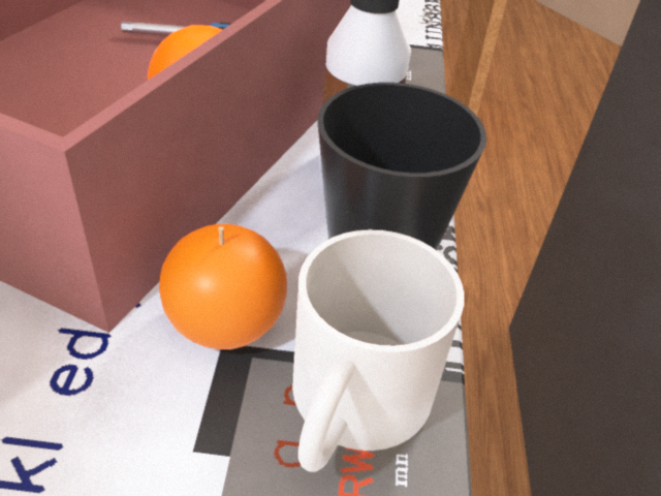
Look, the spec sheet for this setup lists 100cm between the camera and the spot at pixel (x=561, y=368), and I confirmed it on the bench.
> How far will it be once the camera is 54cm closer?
46cm
